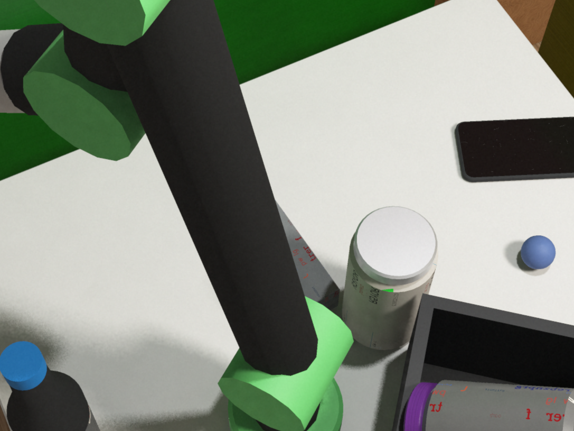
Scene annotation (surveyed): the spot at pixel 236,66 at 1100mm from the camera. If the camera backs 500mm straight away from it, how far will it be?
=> 1600mm.
